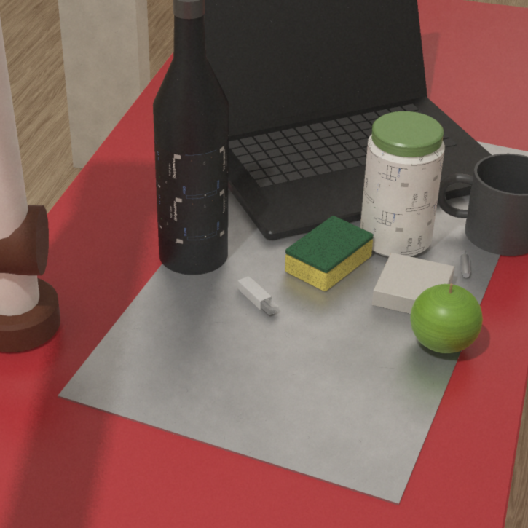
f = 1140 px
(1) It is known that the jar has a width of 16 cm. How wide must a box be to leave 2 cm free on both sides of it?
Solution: 20 cm
